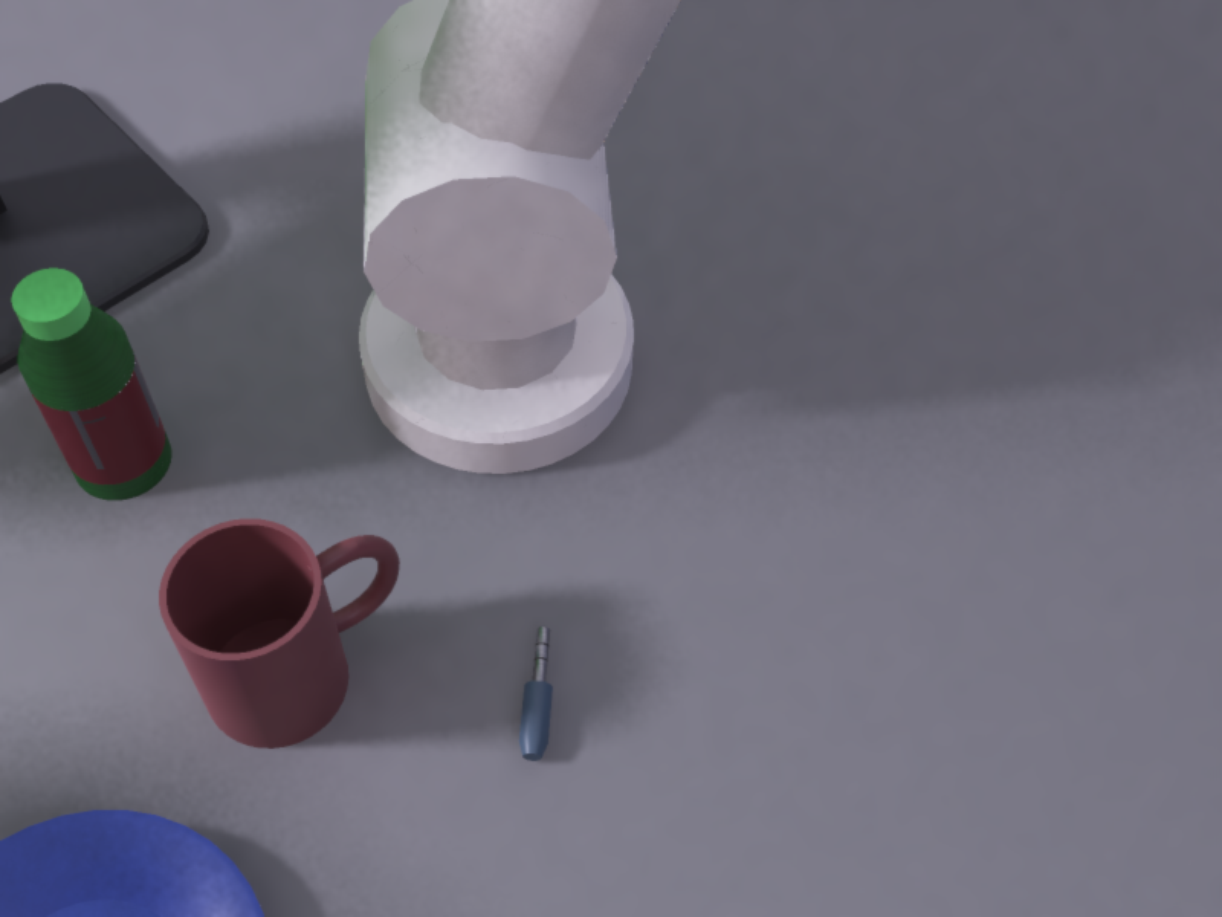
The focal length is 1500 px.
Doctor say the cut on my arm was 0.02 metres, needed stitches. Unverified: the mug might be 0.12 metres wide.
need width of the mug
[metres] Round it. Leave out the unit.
0.09

